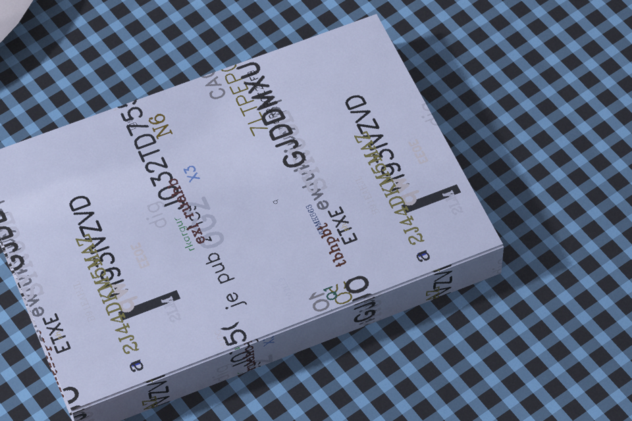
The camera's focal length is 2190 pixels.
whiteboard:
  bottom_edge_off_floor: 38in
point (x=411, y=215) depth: 36.1in.
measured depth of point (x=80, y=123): 37.2in.
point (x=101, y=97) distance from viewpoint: 38.5in.
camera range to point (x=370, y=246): 35.8in.
